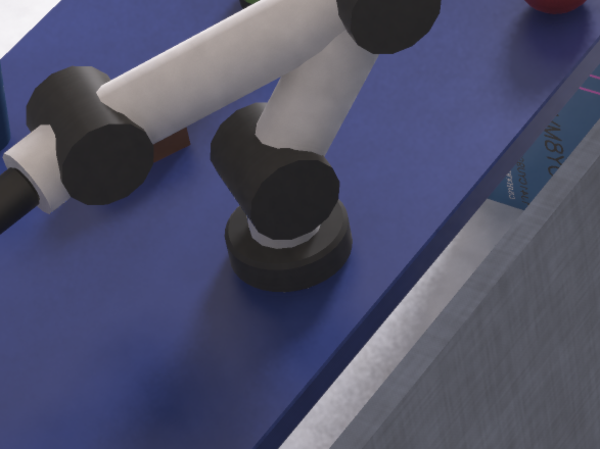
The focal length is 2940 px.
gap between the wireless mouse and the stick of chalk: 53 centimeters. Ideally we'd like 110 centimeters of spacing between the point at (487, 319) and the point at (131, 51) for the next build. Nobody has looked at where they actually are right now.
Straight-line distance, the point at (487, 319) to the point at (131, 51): 93 centimeters.
